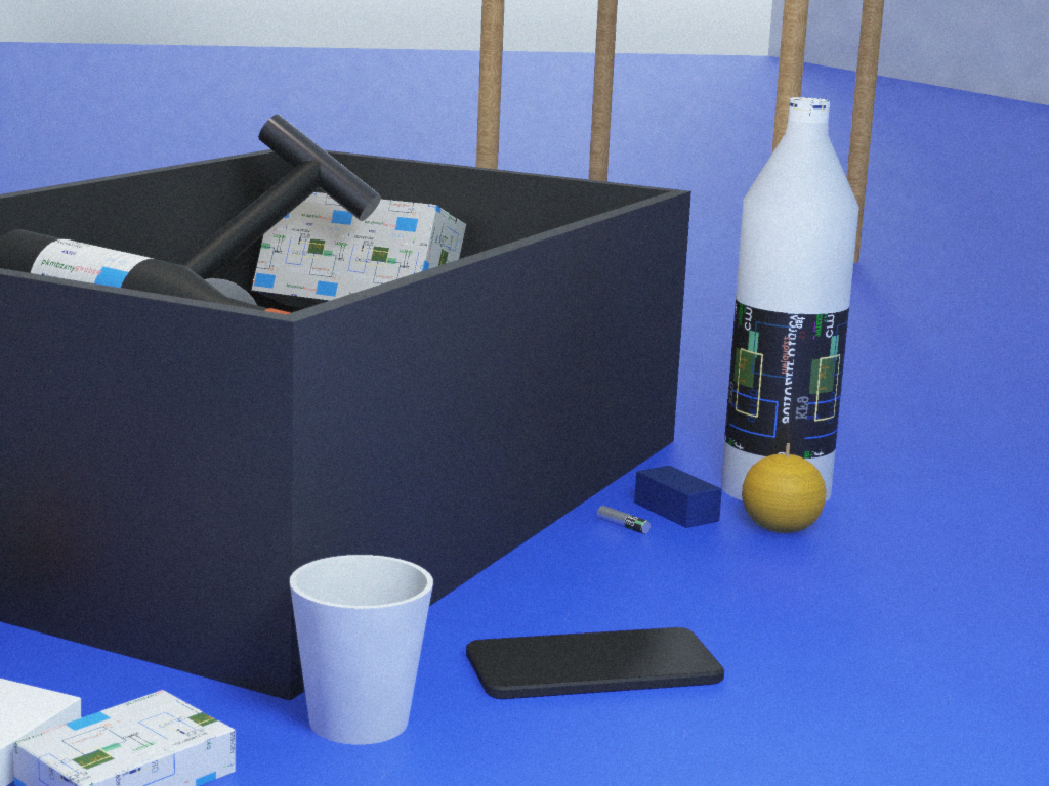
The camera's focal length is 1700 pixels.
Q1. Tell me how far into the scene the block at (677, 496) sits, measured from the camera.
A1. 127.2 centimeters.

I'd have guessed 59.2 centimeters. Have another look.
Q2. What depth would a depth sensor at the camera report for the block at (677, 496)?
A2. 127.2 centimeters.

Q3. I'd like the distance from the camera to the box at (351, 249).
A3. 146.5 centimeters.

